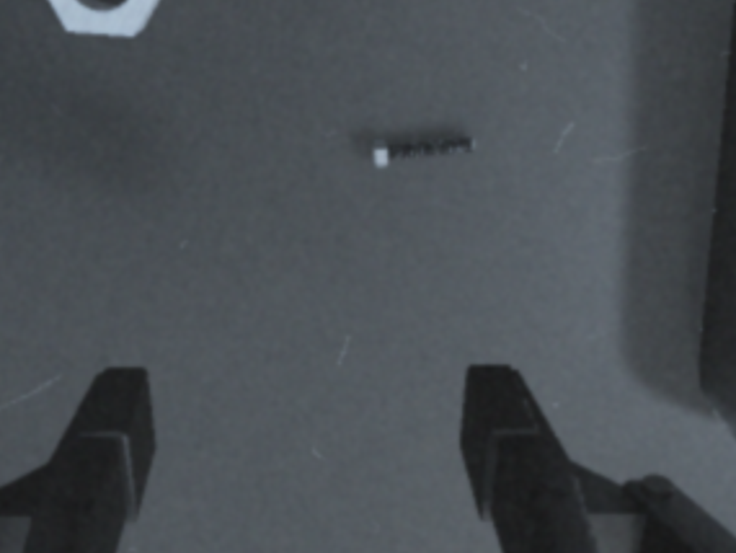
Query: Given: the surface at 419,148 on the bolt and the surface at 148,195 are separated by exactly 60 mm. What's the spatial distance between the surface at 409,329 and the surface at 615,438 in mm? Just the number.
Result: 63
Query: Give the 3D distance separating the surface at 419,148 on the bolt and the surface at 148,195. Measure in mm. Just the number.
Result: 60
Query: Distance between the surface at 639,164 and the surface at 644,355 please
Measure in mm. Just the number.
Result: 48
